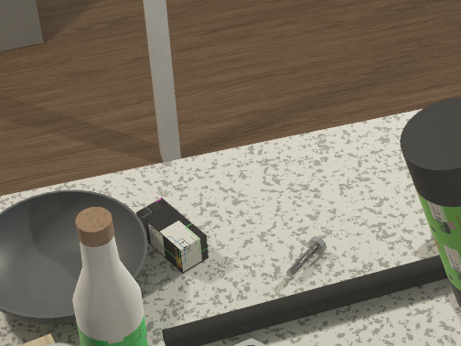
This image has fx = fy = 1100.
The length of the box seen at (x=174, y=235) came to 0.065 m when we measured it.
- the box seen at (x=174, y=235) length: 0.065 m.
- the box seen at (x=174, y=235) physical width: 0.034 m.
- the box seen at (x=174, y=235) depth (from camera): 0.86 m.
